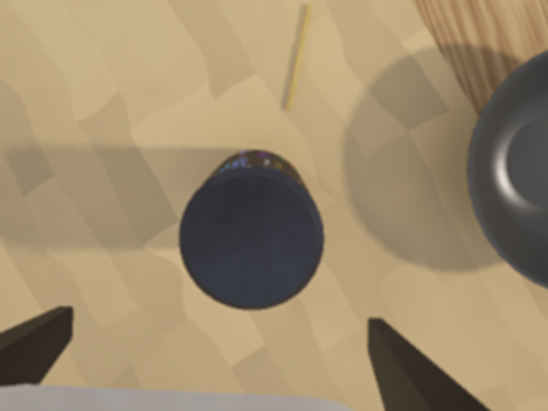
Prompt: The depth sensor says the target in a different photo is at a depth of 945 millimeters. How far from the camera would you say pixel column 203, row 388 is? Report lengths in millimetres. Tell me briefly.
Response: About 366 mm.

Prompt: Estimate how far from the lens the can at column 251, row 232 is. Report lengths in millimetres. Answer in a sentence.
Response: It's roughly 228 mm from the lens.

